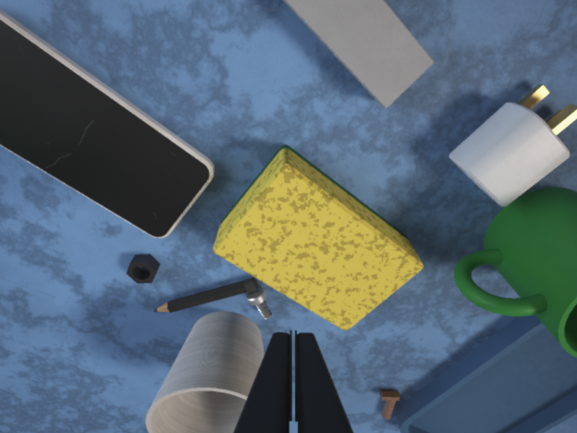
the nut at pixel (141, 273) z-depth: 26 centimetres
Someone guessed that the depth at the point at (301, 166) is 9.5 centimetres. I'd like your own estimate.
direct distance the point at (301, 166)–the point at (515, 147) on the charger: 11.3 centimetres
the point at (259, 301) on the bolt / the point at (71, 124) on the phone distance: 16.7 centimetres
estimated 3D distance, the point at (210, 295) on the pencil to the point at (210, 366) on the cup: 5.4 centimetres
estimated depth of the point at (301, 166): 20.3 centimetres
